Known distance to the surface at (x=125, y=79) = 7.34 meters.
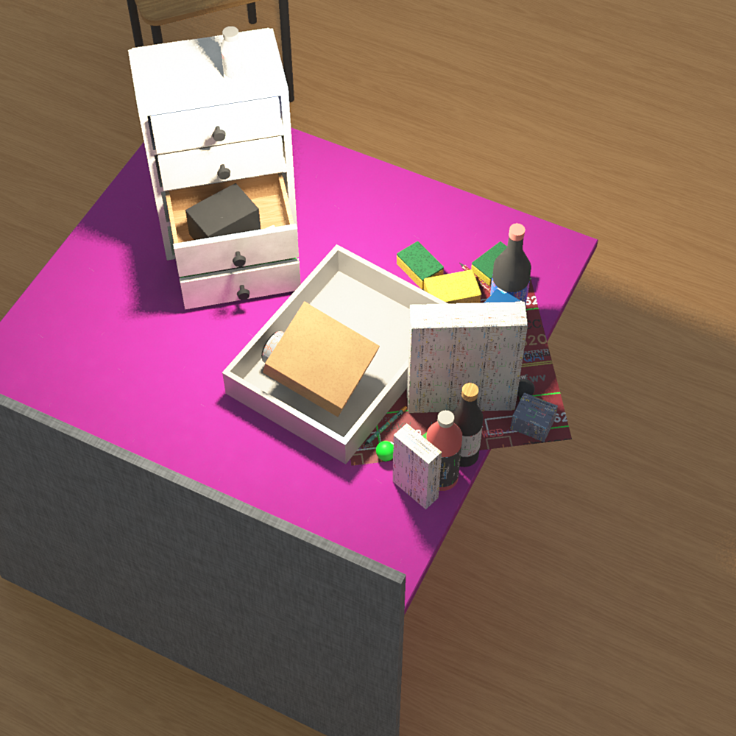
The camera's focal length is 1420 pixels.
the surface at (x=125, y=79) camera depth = 7.34 meters
